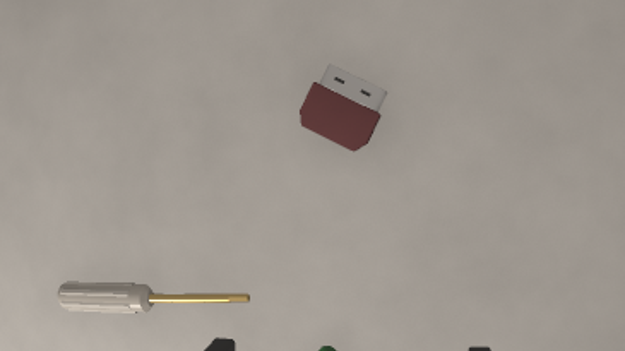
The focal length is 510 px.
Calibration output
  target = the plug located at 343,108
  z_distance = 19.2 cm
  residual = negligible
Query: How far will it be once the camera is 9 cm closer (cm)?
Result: 10.2 cm.
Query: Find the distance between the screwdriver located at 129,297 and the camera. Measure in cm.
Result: 21.1 cm.
